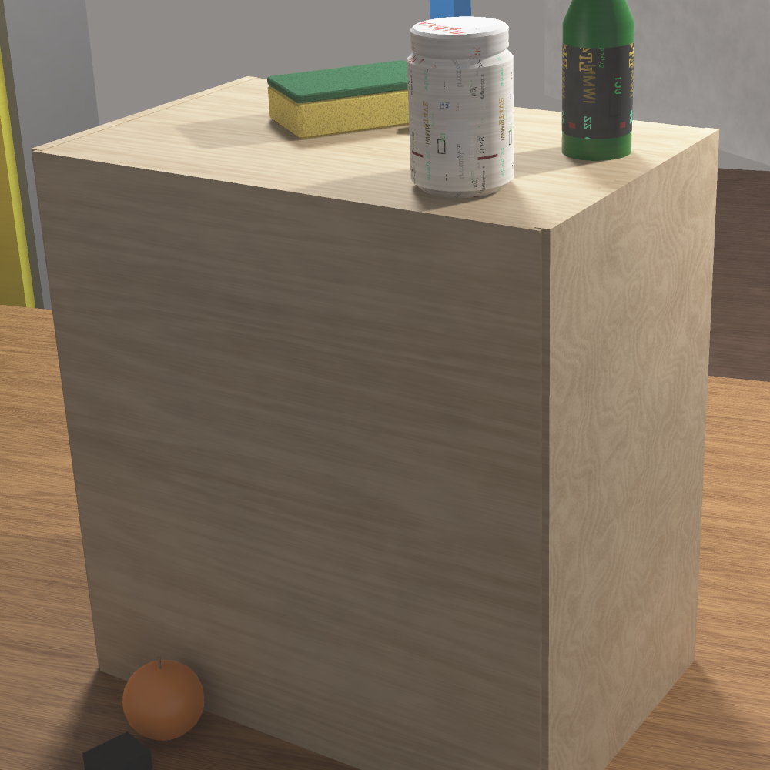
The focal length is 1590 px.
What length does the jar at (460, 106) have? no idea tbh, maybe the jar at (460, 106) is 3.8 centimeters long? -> ~11.3 centimeters
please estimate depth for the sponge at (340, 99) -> ~115.1 centimeters
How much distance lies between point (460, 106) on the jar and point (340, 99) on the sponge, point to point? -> ~19.7 centimeters
